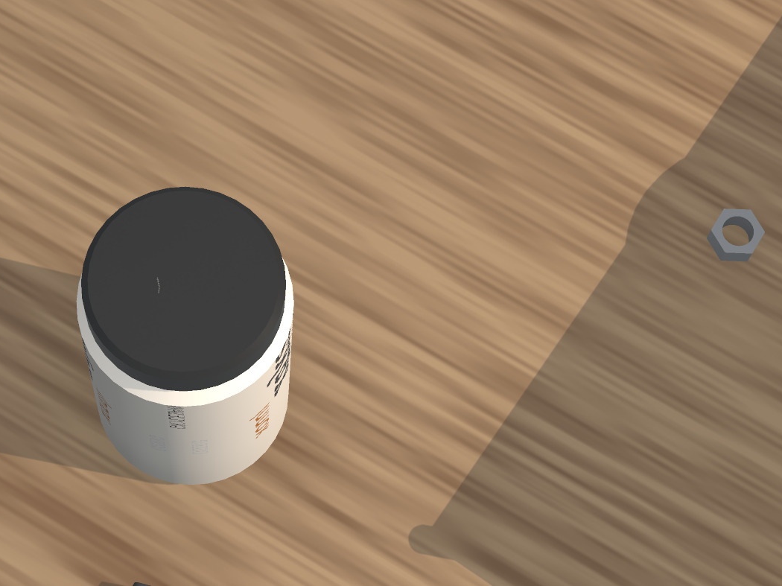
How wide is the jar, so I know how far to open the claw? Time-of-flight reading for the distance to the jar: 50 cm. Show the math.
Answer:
Depth = 50.0 cm (as stated)
Opposite edges: (80, 329), (291, 341)
Size in the image = √((291 − 80)² + (341 − 329)²) = 211 px
Focal length ≈ 2320 px
Actual size = depth × size in the image / focal length = 50.0 × 211 / 2320 = 4.5 cm
